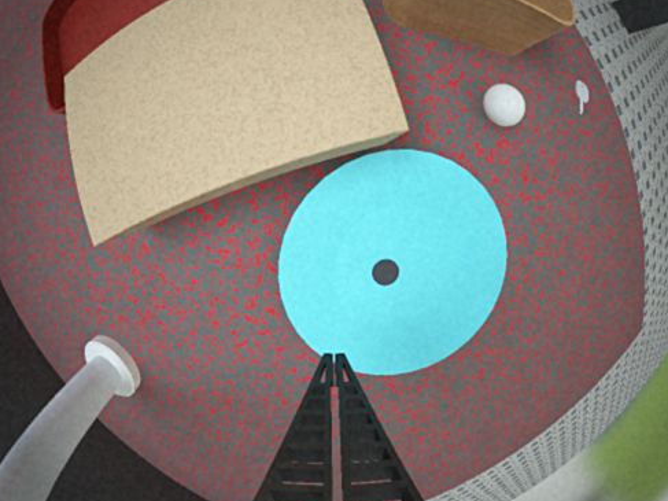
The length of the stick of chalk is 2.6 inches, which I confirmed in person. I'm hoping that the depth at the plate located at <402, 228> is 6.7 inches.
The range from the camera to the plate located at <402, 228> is 9.2 inches.
